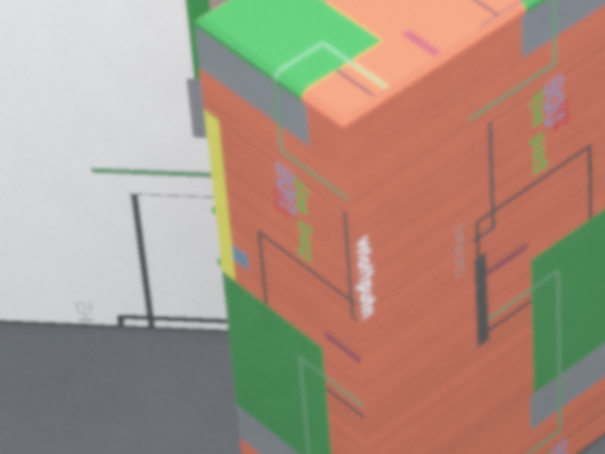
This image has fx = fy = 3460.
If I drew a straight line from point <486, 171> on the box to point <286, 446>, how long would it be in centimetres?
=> 5.6 centimeters.
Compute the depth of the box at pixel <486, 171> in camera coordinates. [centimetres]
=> 44.3 centimeters.
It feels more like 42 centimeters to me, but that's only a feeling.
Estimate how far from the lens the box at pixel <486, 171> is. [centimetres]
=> 44.3 centimeters.
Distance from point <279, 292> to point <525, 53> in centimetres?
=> 4.7 centimeters.
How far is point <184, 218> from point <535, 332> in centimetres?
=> 6 centimeters.
